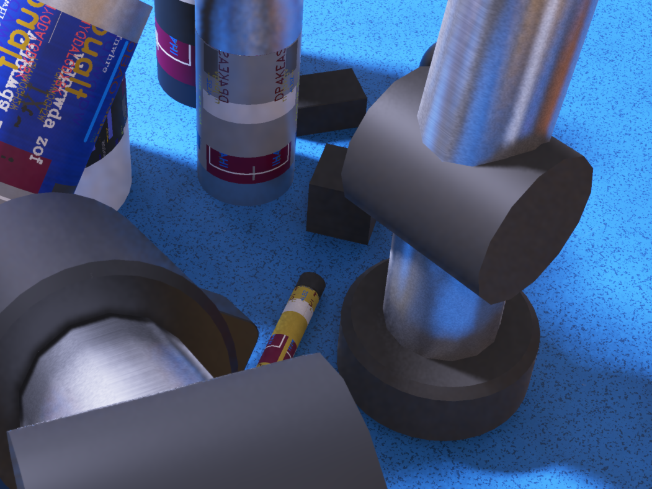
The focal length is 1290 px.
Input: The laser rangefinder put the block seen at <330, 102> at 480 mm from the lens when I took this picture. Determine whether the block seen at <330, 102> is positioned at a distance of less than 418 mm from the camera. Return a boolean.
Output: False
